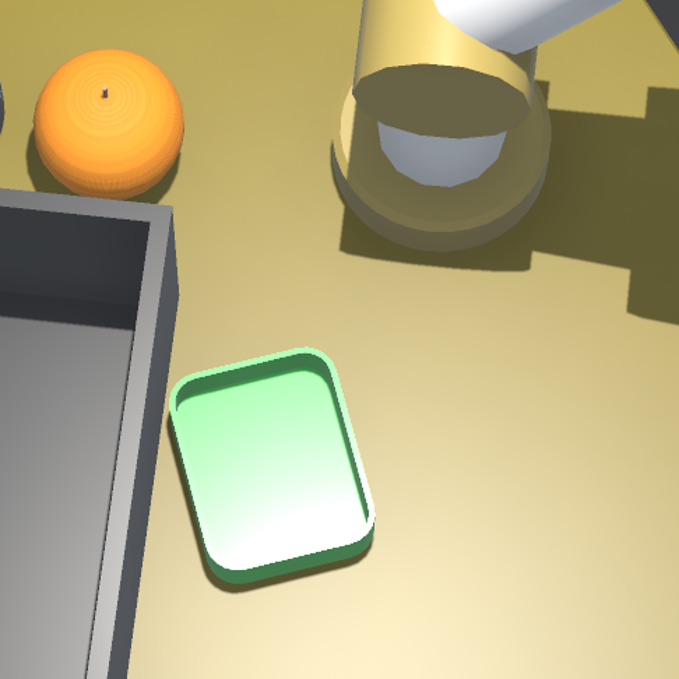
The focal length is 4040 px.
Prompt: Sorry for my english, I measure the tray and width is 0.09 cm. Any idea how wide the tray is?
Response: That 0.09 cm doesn't fit this picture. I'd estimate 0.09 meters.

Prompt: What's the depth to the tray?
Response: 2.06 meters

